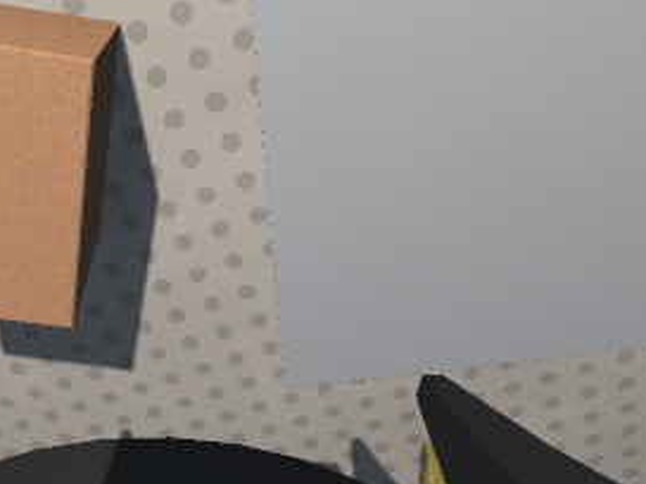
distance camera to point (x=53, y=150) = 5.9 inches
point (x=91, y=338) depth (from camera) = 10.4 inches
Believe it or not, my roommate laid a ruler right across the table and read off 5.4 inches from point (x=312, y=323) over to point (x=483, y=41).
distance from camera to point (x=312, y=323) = 11.3 inches
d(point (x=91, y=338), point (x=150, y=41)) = 5.6 inches
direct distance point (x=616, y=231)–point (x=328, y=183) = 5.1 inches
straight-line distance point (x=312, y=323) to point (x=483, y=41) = 5.4 inches
